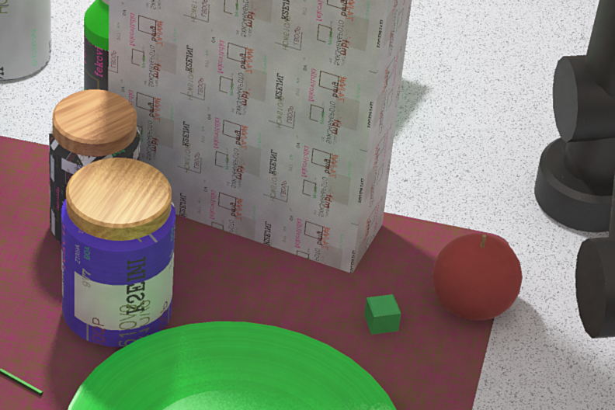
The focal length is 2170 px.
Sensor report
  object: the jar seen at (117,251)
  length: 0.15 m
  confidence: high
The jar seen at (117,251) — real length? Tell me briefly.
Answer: 0.15 m.
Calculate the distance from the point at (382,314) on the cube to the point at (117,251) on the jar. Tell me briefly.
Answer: 0.23 m
